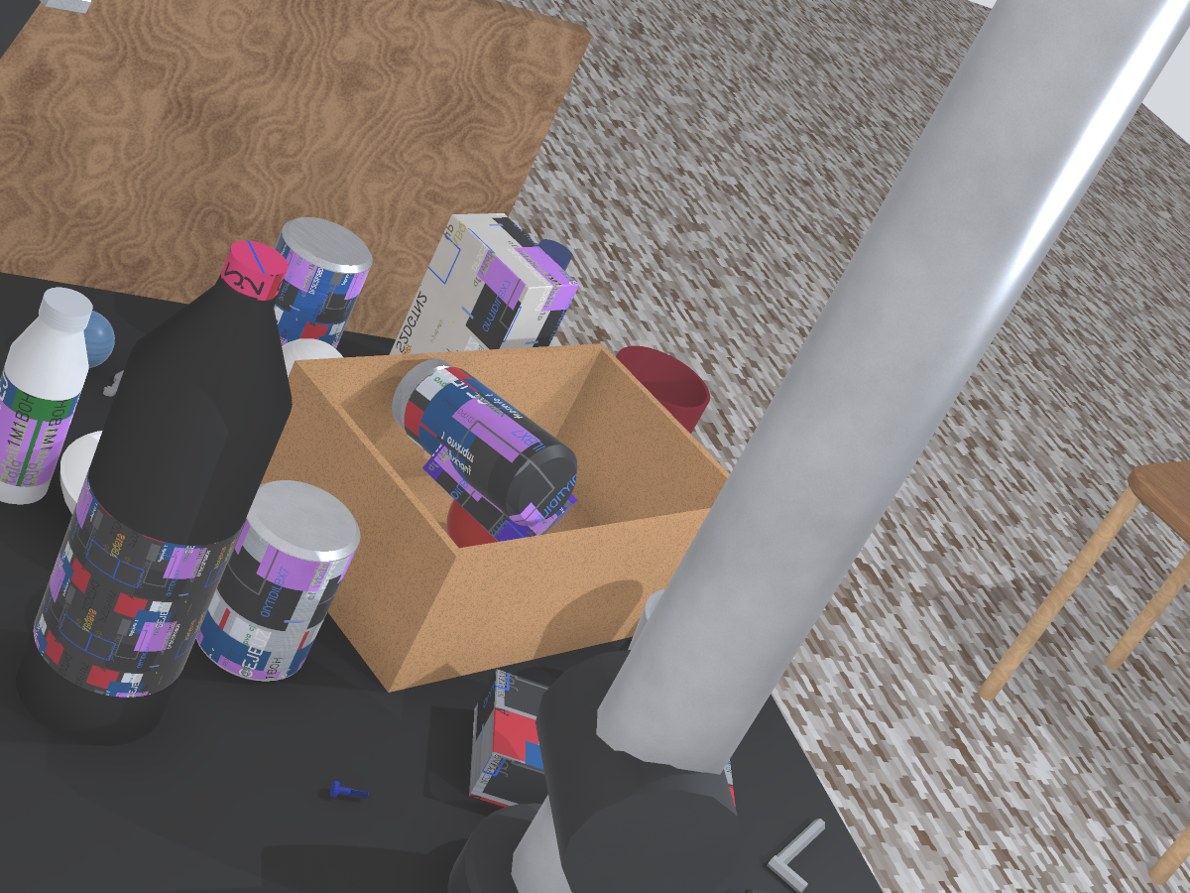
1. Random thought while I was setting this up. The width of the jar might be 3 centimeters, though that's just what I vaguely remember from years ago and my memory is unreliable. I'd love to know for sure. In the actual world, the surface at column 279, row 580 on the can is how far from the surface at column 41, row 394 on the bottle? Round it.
About 20 centimeters.
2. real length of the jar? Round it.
About 15 centimeters.
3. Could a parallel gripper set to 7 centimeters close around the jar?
Yes.
